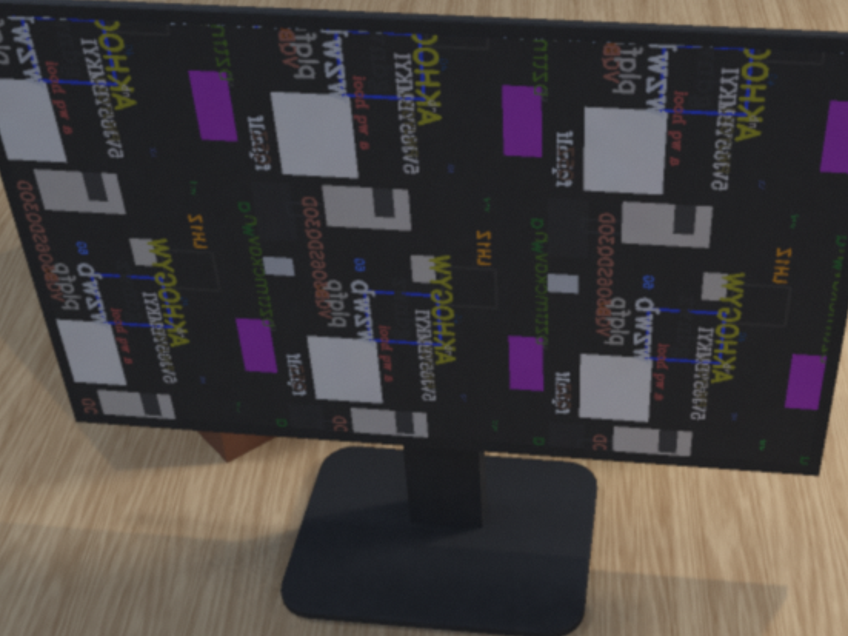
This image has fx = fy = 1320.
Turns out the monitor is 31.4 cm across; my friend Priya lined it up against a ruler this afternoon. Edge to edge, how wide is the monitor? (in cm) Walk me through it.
Actual size: about 31.4 cm (as stated)
There's nothing to calculate: the width is 31.4 cm.
